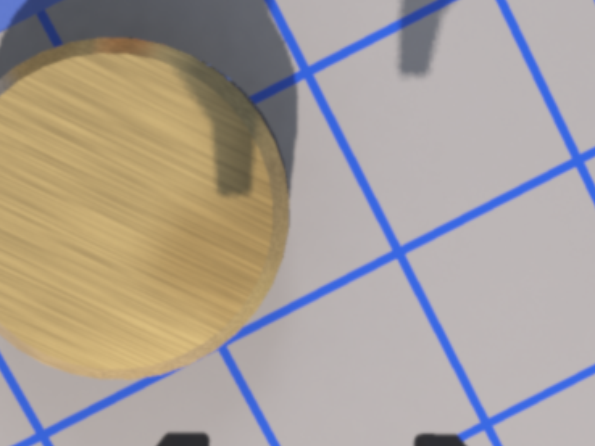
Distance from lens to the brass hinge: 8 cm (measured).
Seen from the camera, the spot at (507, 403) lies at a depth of 24.2 cm.
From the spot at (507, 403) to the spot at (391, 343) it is 3.9 cm.
